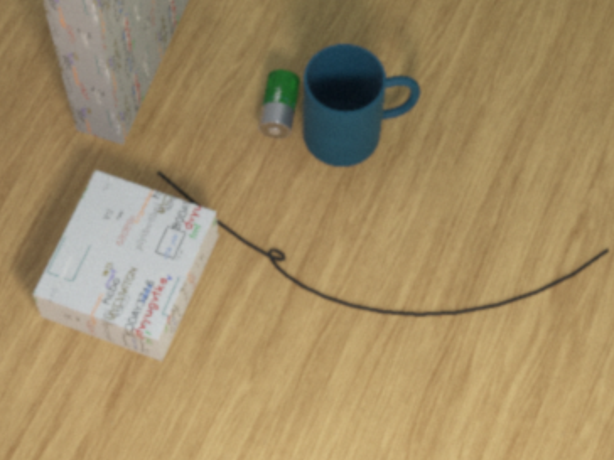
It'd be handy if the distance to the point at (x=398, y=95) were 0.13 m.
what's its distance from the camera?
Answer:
1.47 m.
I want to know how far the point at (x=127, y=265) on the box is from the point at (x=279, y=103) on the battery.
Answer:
0.23 m.
